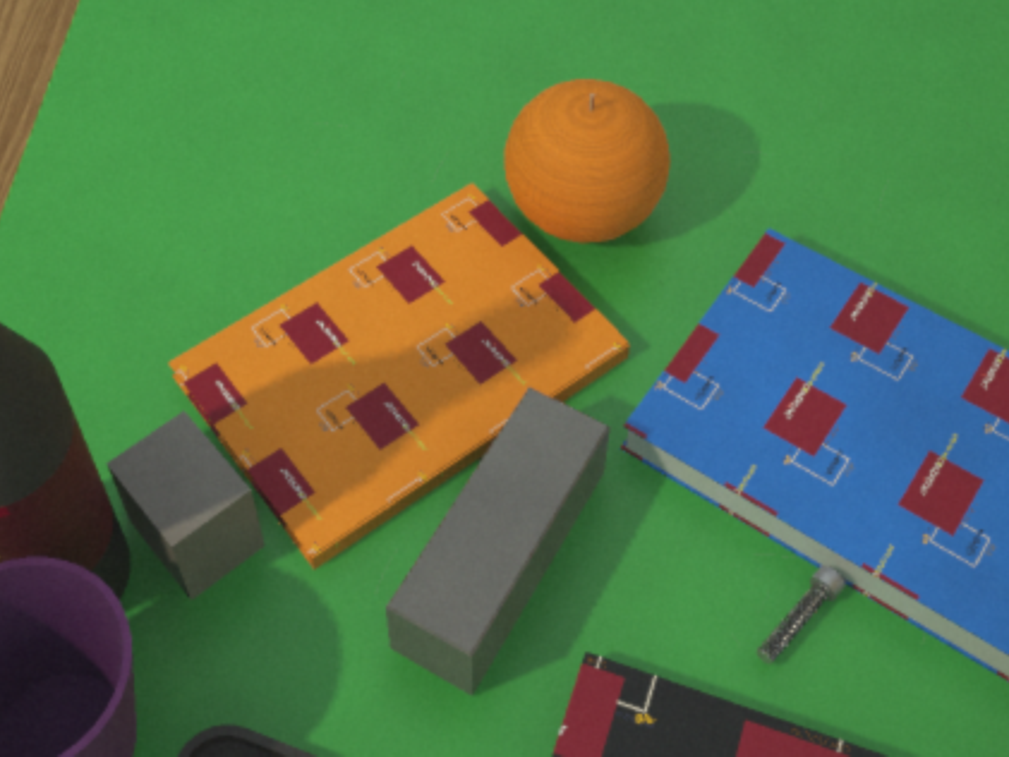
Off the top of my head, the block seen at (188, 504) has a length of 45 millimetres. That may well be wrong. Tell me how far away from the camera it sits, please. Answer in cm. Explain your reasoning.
Actual size ~ 6.7 cm
Endpoints: (141, 440), (236, 566)
Size in the image = sqrt((236 - 141)**2 + (566 - 440)**2) = 158 px
Focal length ~ 1500 px
Depth = focal length * actual size / size in the image = 1500 * 6.7 / 158 = 63.6 cm
